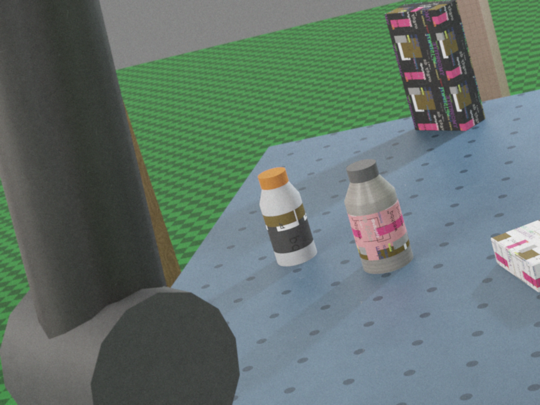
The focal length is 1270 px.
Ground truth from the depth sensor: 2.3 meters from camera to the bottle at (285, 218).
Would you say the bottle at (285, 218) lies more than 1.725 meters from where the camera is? yep
